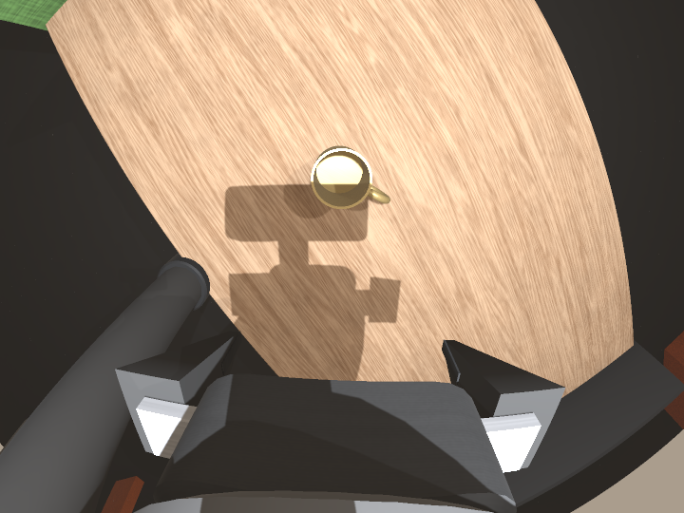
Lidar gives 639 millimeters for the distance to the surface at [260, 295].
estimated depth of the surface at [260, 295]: 639 millimeters
